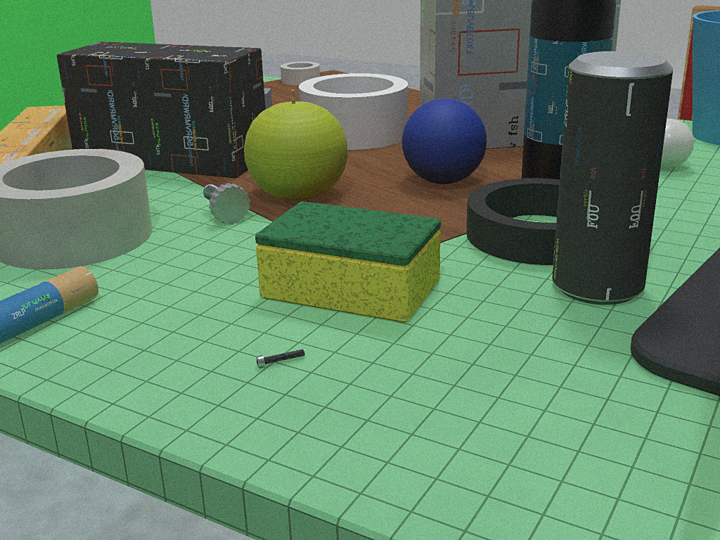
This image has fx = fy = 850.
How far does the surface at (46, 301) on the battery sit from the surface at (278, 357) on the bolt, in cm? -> roughly 14.1 centimeters
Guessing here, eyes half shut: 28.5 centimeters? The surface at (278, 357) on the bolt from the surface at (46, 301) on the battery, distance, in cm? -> roughly 14.1 centimeters
